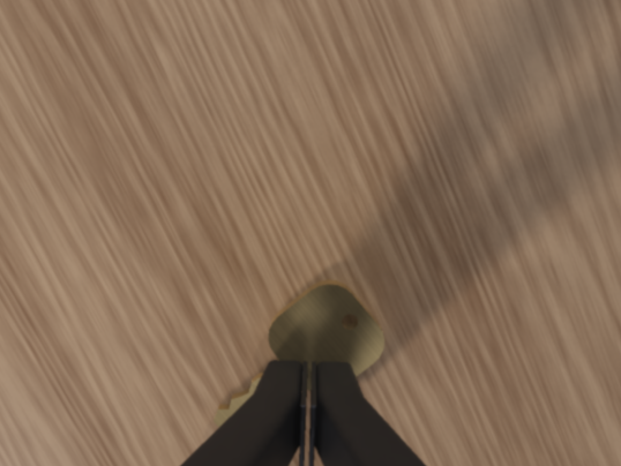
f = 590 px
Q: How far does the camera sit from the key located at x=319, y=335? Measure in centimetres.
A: 14.7 cm
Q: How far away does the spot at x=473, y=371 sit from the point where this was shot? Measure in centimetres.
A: 15.3 cm
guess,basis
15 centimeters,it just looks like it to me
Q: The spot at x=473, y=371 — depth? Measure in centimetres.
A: 15.3 cm
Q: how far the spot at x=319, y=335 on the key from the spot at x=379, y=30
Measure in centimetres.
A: 7.4 cm
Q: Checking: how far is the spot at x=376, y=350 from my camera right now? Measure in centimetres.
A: 14.7 cm
